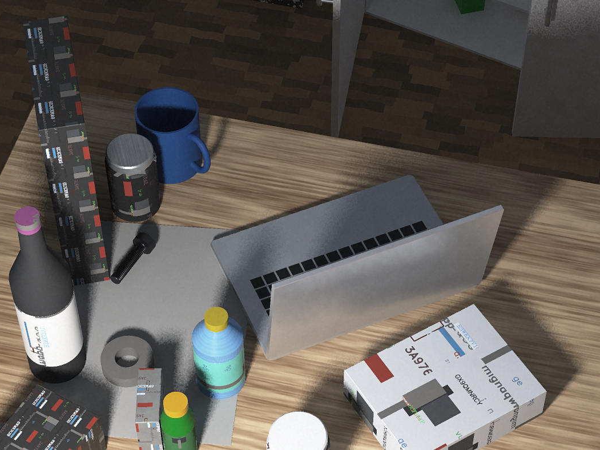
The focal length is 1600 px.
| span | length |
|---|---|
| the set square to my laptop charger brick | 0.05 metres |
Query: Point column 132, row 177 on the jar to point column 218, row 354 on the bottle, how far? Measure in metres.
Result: 0.32 metres
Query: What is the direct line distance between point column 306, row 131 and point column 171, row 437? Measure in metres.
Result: 1.36 metres
